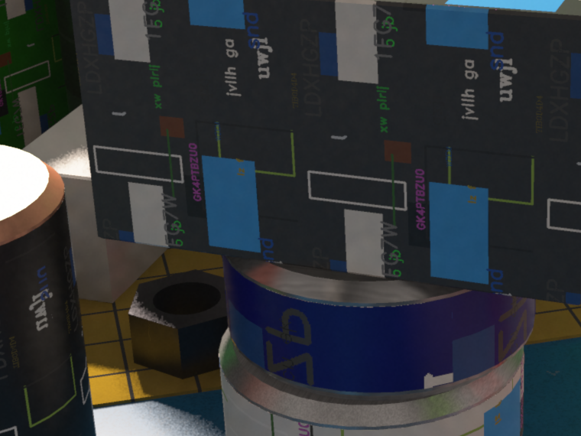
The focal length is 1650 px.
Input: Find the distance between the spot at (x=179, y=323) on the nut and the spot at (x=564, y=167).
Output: Approximately 220 mm.
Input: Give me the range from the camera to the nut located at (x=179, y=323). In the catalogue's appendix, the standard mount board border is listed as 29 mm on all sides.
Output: Looks like 568 mm.
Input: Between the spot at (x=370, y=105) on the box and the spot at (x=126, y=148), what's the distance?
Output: Looks like 70 mm.
